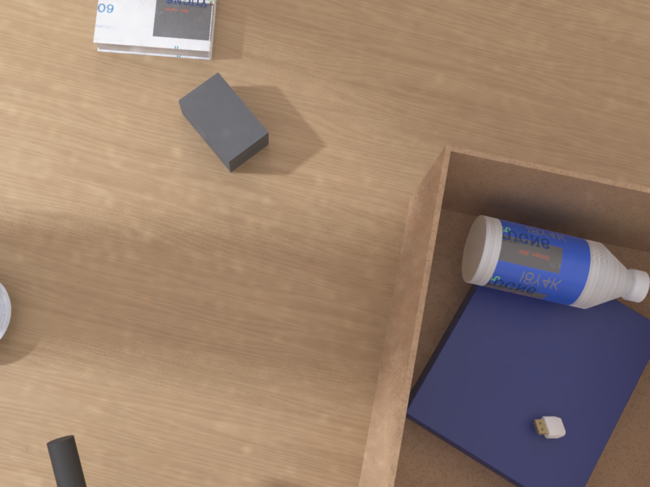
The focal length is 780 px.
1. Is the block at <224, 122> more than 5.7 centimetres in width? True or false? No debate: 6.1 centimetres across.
true
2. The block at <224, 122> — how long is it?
9.8 centimetres
